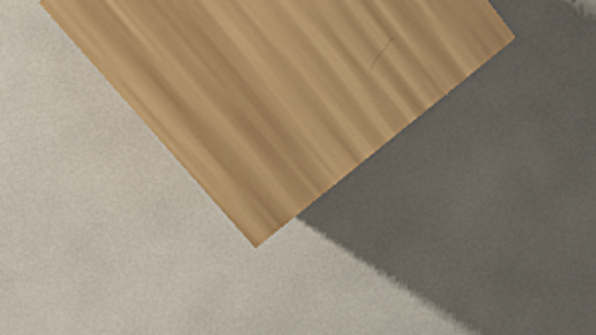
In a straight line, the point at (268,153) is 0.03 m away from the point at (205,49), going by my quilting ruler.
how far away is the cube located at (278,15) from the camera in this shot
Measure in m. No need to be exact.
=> 0.2
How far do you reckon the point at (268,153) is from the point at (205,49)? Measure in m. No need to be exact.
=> 0.03
